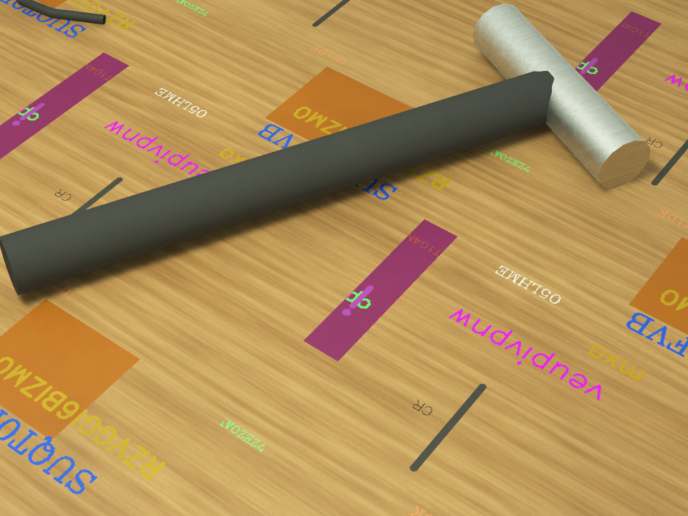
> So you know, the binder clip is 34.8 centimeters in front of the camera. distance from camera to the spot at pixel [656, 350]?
51.7 centimeters
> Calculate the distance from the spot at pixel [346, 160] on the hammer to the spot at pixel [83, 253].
11.9 centimeters
